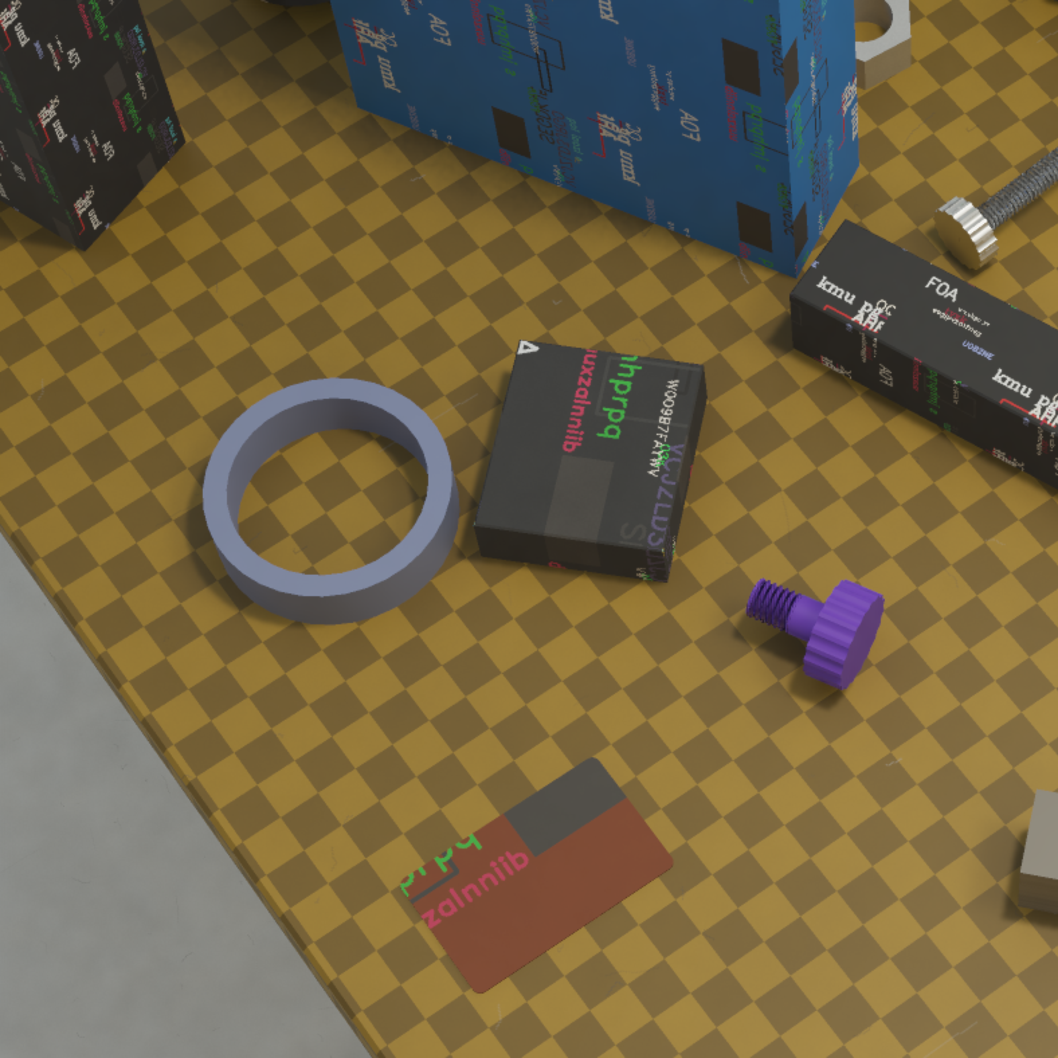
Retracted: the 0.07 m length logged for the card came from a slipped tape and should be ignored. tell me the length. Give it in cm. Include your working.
Depth ≈ 124.7 cm
Edge pixels: (438, 939), (634, 808)
Size in pixels = sqrt((634 - 438)^2 + (939 - 808)^2) = 236 px
Focal length ≈ 3430 px
Actual size = depth * size in pixels / focal length = 124.7 * 236 / 3430 = 8.6 cm
